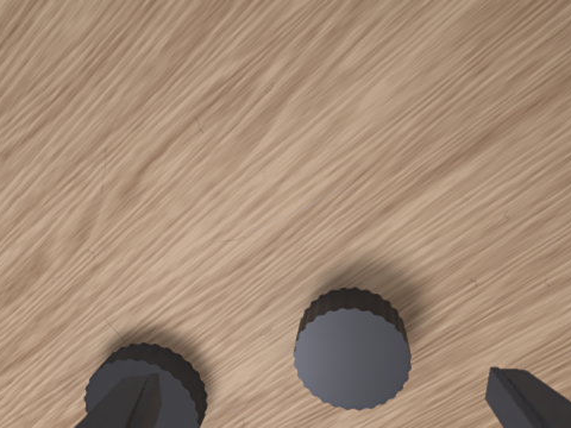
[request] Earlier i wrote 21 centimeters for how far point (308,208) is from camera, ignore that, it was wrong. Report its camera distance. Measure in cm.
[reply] 19
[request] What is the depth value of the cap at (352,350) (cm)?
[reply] 18
